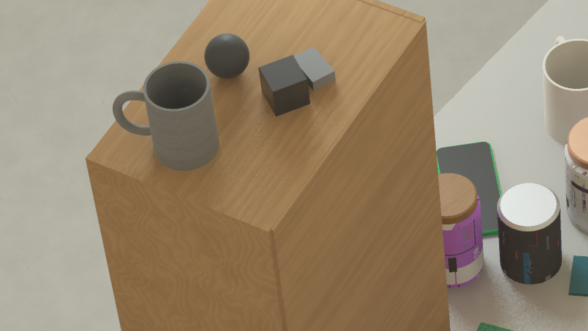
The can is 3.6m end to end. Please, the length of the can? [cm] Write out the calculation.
3.6m can't be right, so I'll go by the picture.
Distance from the camera ≈ 384.0 cm
Edges: (527, 182), (531, 284)
Span in pixels = √((531 - 527)² + (284 - 182)²) = 102 px
Focal length ≈ 3230 px
Real span = distance from the camera · span in pixels / focal length = 384.0 · 102 / 3230 = 12.1 cm
